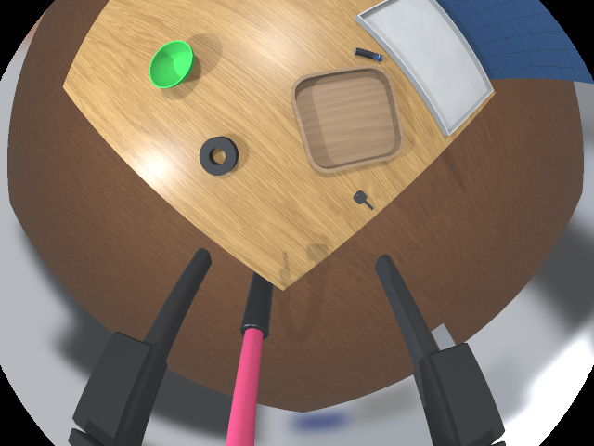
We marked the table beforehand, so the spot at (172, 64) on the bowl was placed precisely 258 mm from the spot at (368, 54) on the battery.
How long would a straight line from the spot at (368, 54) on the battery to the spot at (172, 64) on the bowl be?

258 mm

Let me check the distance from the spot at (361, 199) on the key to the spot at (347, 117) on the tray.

113 mm

